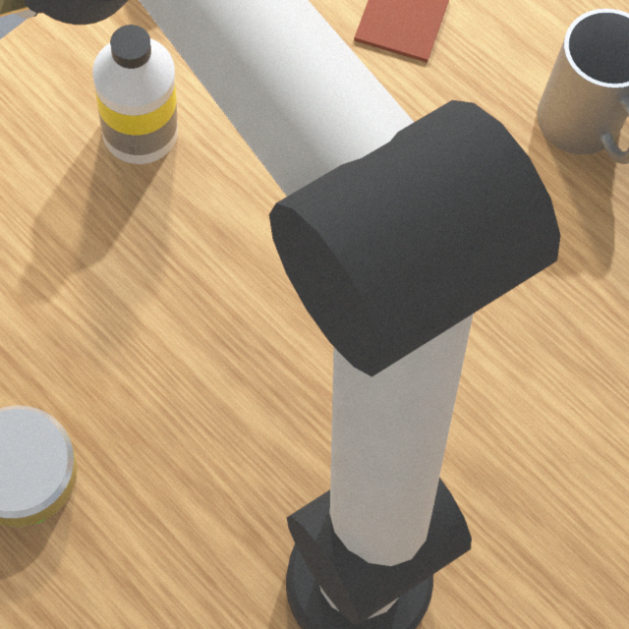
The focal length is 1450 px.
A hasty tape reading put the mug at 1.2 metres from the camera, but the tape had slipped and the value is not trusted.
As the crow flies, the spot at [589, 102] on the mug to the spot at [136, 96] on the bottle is 0.347 metres.
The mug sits 1.113 metres from the camera.
